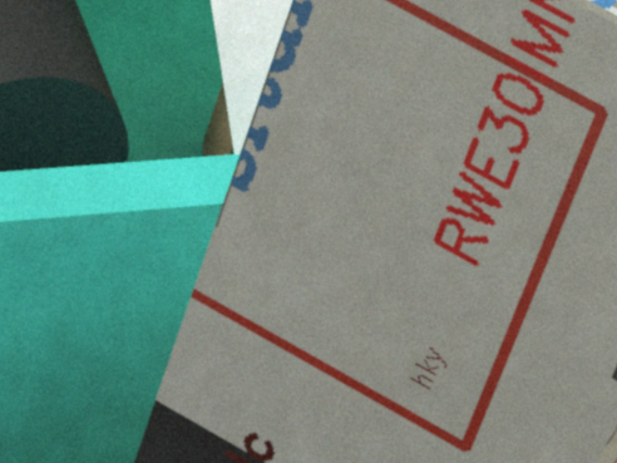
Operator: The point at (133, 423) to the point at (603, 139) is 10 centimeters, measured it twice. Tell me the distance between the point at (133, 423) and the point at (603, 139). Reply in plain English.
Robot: Going straight from the point at (133, 423) to the point at (603, 139) covers 10 centimeters.
